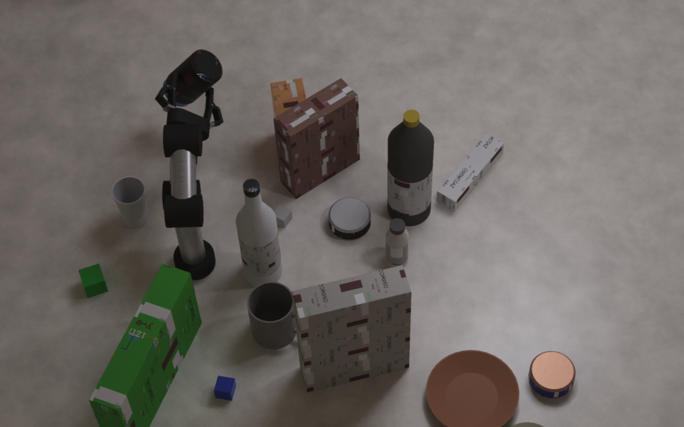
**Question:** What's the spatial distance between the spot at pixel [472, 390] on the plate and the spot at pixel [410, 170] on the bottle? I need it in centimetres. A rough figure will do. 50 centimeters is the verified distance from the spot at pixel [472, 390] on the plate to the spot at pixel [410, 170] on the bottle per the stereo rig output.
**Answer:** 50 centimeters.

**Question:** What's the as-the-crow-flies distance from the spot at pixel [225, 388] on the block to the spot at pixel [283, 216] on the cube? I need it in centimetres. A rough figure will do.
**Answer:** Roughly 46 centimeters.

